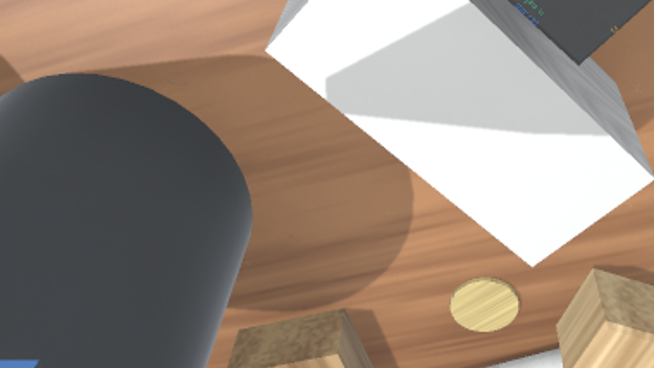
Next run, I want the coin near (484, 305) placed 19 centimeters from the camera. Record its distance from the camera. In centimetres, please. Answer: Roughly 22.7 cm.
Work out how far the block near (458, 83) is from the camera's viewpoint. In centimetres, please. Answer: The depth is 14.2 cm.
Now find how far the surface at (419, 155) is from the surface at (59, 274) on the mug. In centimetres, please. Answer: 7.2 cm or so.
